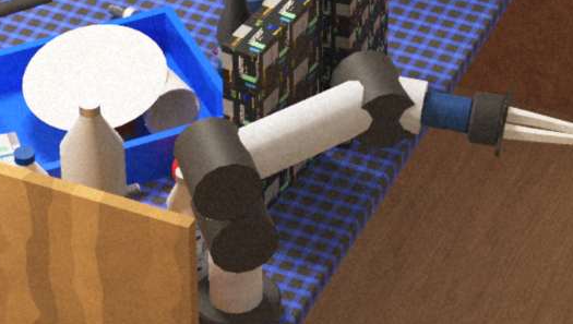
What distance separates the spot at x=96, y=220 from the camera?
3.49 m

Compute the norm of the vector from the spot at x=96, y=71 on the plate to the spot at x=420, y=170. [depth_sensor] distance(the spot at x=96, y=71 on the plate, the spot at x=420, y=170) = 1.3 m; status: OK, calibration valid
1.3 m

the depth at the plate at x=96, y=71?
4.28 m

